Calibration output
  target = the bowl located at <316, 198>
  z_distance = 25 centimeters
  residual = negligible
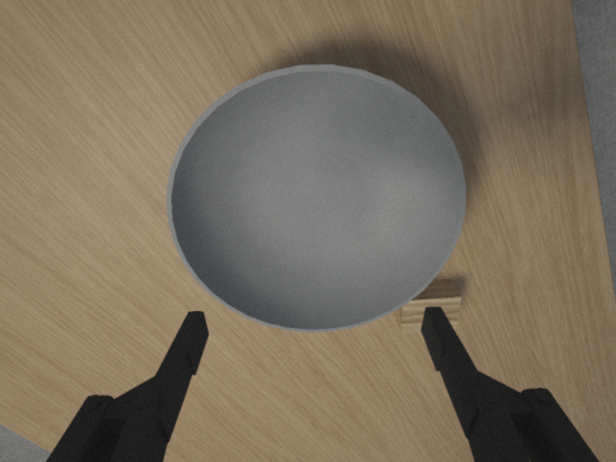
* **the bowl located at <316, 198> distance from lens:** 25 centimeters.
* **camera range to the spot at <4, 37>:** 20 centimeters.
